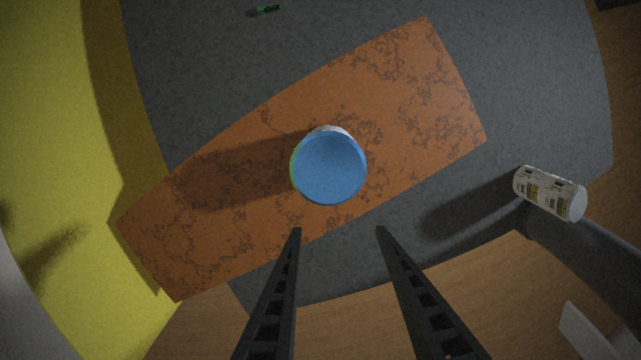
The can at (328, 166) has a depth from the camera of 24.1cm.
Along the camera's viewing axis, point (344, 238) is 38.1cm out.
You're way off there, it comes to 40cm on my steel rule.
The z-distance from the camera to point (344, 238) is 40cm.
